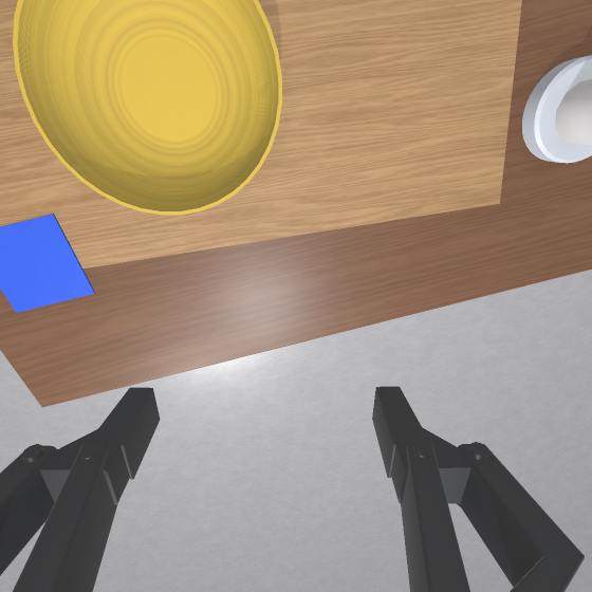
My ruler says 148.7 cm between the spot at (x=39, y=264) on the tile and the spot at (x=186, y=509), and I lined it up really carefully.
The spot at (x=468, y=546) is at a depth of 174.9 cm.
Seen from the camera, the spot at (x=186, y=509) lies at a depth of 146.7 cm.
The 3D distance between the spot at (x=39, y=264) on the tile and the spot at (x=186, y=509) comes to 148.7 cm.
